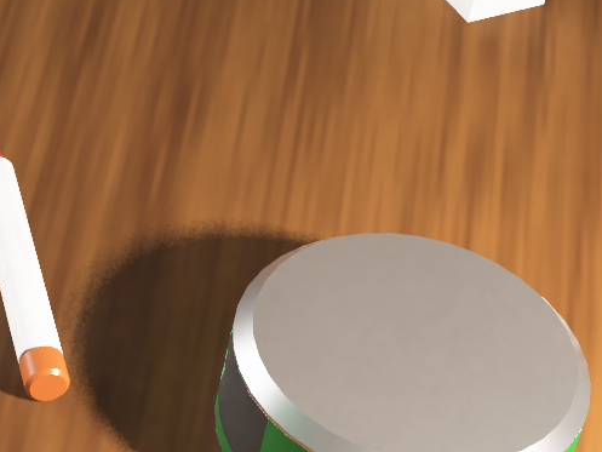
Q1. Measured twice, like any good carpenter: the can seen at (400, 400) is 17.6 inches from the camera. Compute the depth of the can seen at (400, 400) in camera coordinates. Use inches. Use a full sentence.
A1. In camera coordinates, the can seen at (400, 400) has a depth of 17.6 inches.

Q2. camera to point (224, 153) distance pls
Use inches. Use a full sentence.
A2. The distance from the camera to point (224, 153) is 21.1 inches.

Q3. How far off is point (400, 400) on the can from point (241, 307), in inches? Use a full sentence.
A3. The Euclidean distance from point (400, 400) on the can to point (241, 307) measures 1.4 inches.

